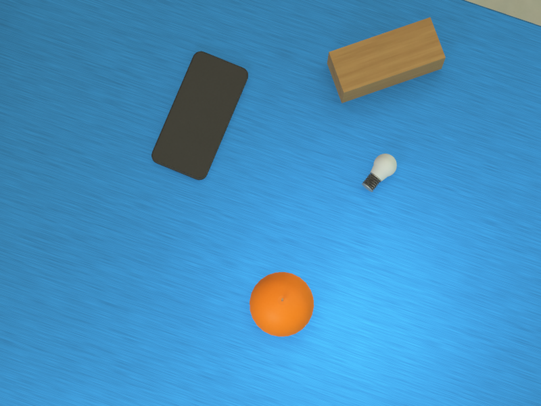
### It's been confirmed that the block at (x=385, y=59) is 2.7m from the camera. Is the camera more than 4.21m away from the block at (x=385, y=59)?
no

